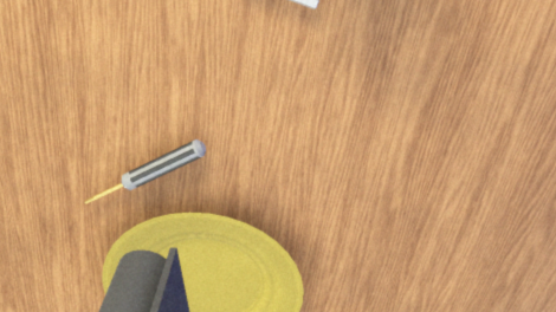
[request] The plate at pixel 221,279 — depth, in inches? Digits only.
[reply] 19
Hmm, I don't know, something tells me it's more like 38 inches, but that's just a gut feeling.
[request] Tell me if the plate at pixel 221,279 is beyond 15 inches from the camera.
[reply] Yes
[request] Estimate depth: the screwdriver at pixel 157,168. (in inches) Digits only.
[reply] 17
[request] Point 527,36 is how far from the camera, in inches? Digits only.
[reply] 15
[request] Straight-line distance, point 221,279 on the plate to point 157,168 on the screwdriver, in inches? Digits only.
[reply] 5
